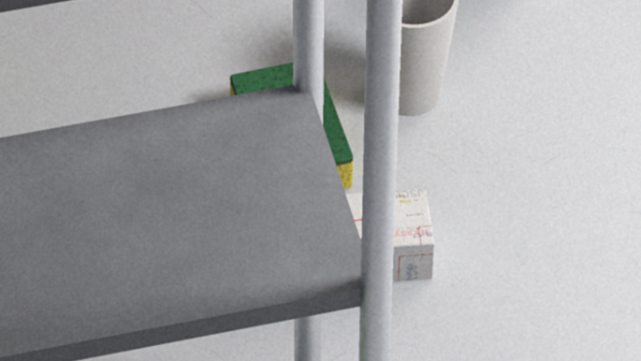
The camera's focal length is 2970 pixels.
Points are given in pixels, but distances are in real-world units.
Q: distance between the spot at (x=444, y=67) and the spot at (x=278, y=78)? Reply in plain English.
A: About 0.13 metres.
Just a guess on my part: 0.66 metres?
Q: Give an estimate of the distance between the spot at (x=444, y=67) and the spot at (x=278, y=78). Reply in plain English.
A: That's roughly 0.13 metres.
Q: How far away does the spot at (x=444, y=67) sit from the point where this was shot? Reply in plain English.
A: 2.27 metres or so.
